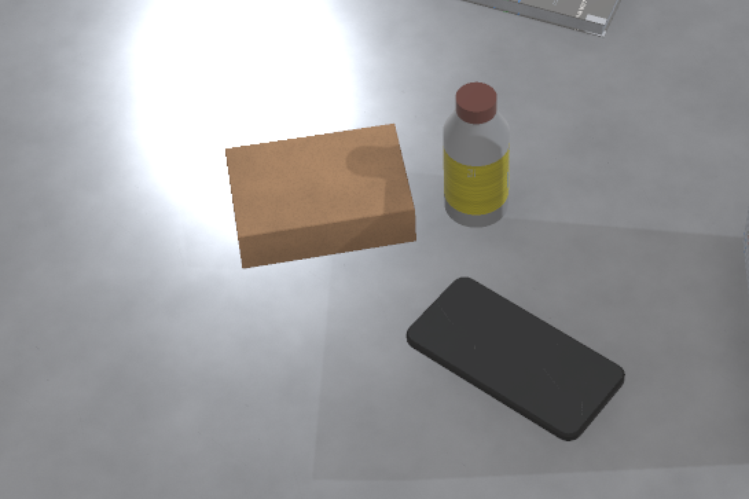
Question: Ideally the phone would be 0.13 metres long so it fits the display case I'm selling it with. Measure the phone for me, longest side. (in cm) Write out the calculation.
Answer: Depth ~ 130.4 cm
Endpoints: (432, 305), (601, 409)
Size in the image = sqrt((601 - 432)**2 + (409 - 305)**2) = 198 px
Focal length ~ 1830 px
True size = depth * size in the image / focal length = 130.4 * 198 / 1830 = 14.1 cm
